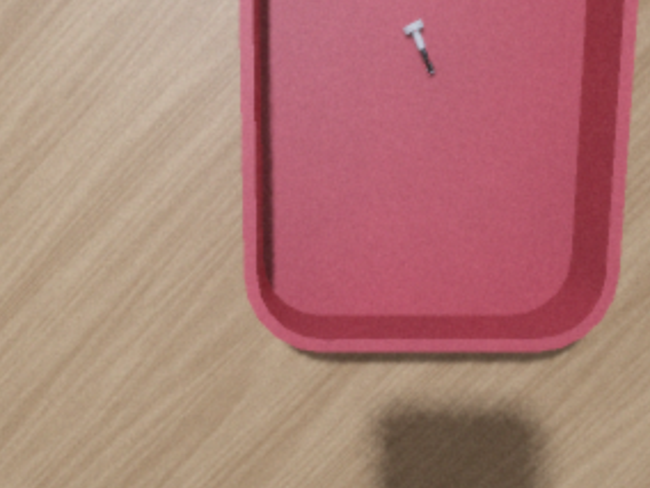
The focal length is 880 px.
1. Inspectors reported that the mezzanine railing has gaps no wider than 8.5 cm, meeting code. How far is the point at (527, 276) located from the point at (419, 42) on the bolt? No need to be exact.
Approximately 10 cm
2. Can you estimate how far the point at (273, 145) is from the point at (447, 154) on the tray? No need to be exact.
Approximately 7 cm
